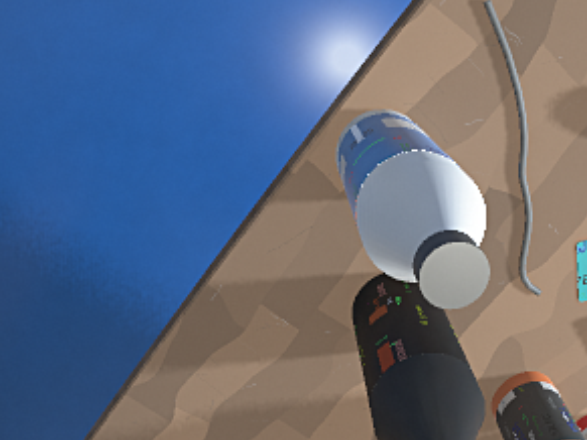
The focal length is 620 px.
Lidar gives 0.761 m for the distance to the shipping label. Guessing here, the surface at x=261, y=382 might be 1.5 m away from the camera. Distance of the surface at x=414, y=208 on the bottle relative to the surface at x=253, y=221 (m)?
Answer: 0.191
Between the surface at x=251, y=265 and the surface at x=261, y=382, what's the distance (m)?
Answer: 0.105
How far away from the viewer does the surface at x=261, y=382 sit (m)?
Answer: 0.489
